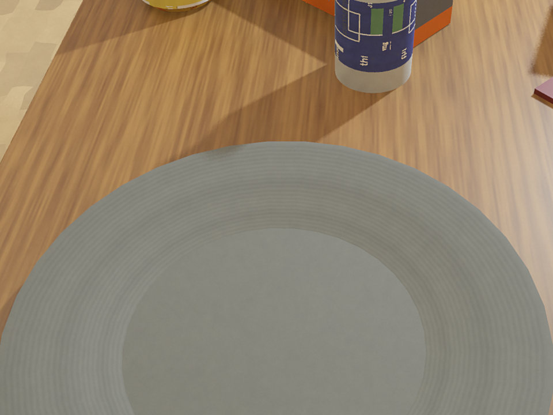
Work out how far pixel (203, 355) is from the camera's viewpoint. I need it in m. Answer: 0.33 m.
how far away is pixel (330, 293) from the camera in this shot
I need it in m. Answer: 0.35 m.
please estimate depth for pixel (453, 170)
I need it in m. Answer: 0.4 m.
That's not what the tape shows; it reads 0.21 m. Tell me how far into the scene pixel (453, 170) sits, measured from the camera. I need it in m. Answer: 0.21 m.
